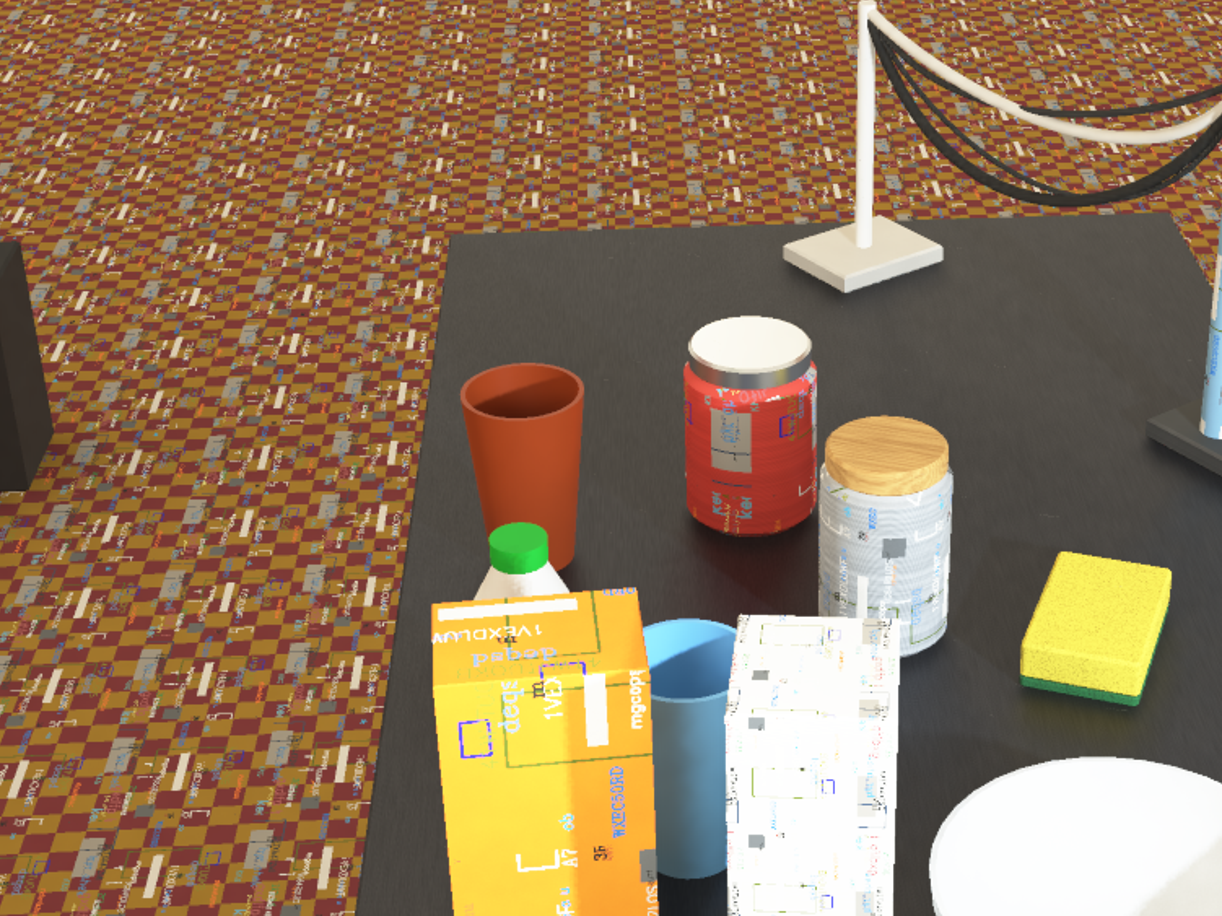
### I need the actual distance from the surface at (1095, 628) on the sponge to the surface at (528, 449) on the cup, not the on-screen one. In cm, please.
34.3 cm.

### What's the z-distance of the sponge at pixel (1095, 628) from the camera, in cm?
124.9 cm.

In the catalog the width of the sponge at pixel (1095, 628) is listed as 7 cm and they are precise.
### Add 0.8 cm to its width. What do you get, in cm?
7.8 cm.

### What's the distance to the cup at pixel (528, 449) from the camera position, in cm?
128.2 cm.

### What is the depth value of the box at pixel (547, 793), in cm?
96.5 cm.

